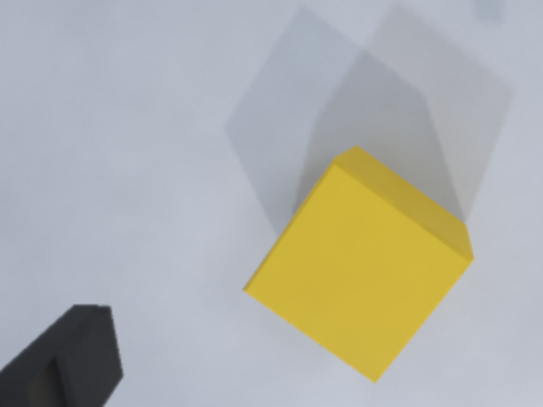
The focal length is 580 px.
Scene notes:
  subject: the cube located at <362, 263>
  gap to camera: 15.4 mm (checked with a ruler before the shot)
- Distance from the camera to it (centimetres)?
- It looks closer to 15.4 cm, so I'd double-check that 15.4 mm.
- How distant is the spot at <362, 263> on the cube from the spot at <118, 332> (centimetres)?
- approx 11.8 cm
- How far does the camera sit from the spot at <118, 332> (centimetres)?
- Close to 23.3 cm.
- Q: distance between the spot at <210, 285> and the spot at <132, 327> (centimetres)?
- roughly 3.6 cm
